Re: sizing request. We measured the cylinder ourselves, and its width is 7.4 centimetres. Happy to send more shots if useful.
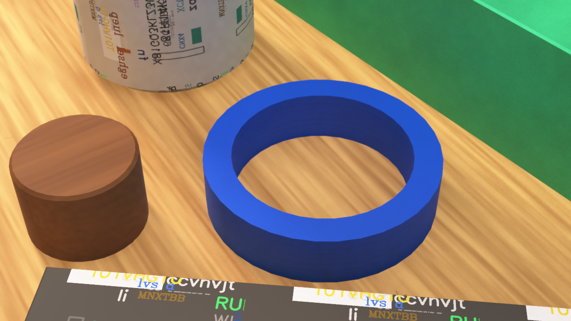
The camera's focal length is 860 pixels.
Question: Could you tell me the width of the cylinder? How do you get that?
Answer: Actual size: about 7.4 cm, as given
No estimate is needed, so the answer is 7.4 cm.
